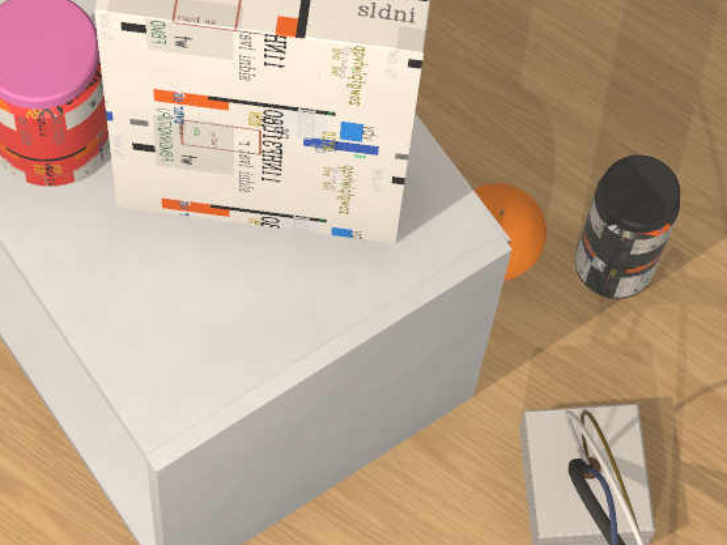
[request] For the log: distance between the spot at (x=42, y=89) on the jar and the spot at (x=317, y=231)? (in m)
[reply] 0.22 m
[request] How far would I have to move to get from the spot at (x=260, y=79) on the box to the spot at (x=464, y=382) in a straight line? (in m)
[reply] 0.5 m
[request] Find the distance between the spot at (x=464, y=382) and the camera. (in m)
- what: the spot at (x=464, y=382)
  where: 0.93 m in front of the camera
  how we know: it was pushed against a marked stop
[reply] 0.93 m
